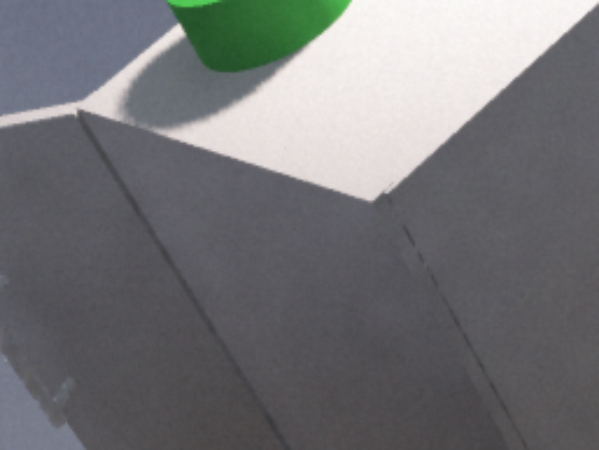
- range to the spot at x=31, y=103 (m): 4.066
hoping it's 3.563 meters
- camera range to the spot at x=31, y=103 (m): 4.066
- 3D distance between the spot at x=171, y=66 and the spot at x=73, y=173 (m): 0.101
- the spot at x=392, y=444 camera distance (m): 1.325
